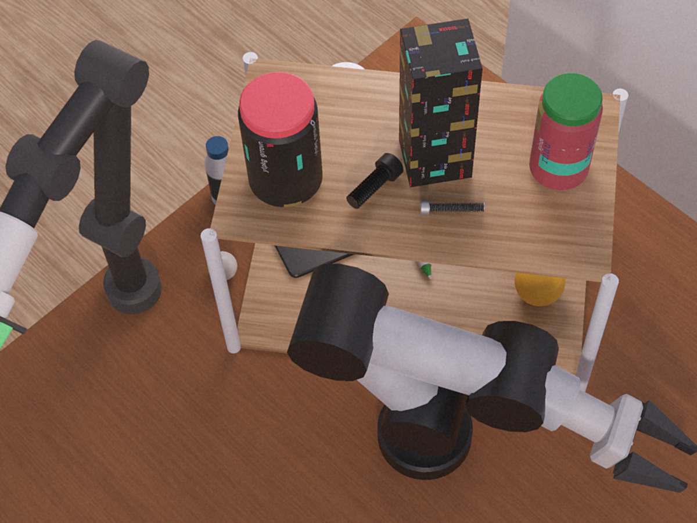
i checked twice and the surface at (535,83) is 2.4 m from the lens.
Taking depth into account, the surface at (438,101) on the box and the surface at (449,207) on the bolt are 0.15 m apart.
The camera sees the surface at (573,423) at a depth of 1.54 m.
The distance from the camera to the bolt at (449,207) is 1.51 m.
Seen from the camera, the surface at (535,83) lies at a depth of 2.4 m.
